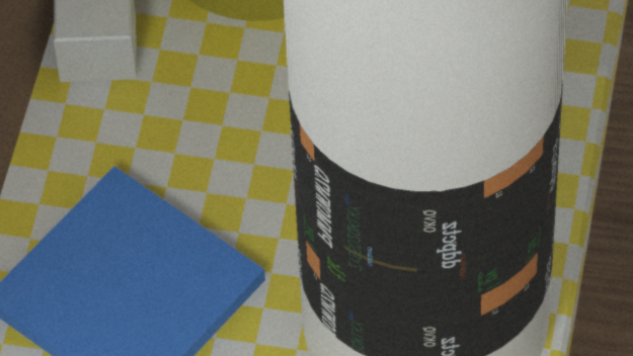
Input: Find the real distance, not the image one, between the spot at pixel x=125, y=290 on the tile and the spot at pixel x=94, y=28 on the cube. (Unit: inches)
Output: 4
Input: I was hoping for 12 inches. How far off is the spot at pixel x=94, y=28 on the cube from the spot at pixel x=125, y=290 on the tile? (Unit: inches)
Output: 4
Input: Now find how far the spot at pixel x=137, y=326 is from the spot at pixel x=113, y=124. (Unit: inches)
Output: 3.6
